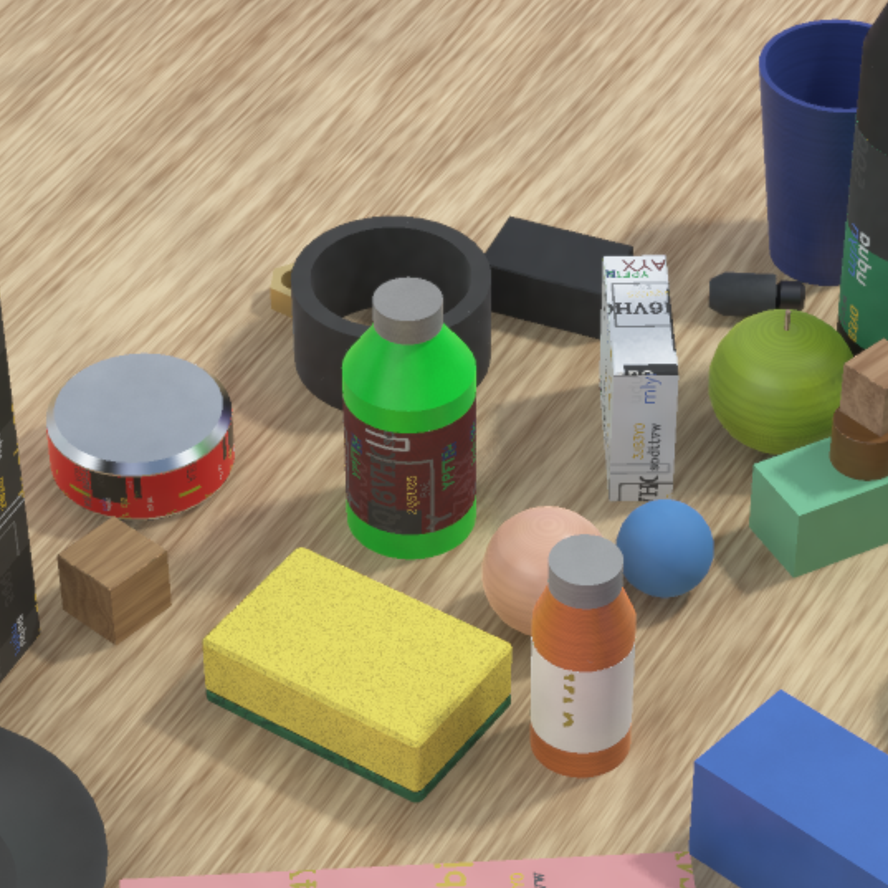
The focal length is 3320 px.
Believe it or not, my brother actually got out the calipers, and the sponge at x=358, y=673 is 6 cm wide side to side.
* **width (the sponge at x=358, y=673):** 6 cm
